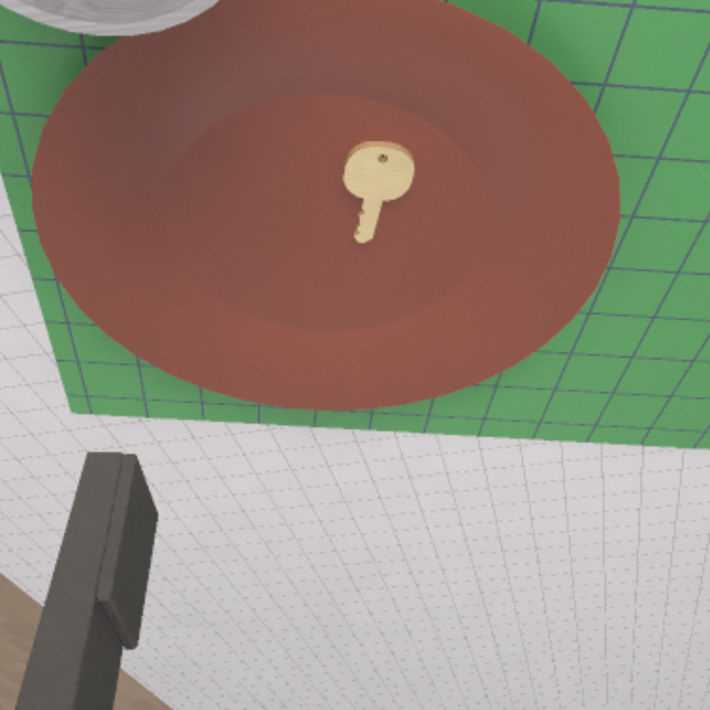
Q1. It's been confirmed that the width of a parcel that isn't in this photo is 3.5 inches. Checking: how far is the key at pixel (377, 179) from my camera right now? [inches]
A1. roughly 13.7 inches

